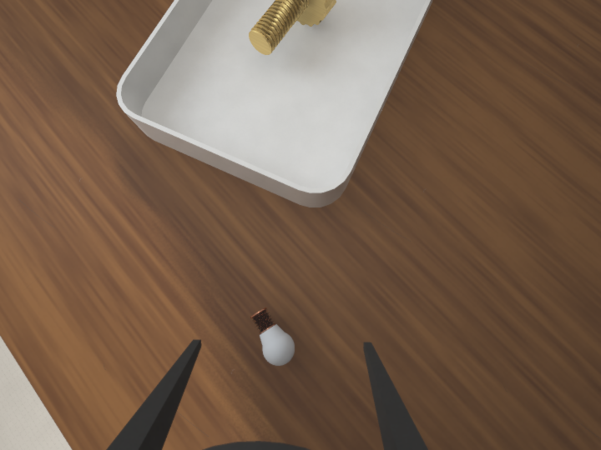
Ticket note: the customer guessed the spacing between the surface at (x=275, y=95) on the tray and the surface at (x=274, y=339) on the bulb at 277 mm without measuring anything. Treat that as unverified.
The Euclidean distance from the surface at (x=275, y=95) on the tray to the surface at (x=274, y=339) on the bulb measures 174 mm.
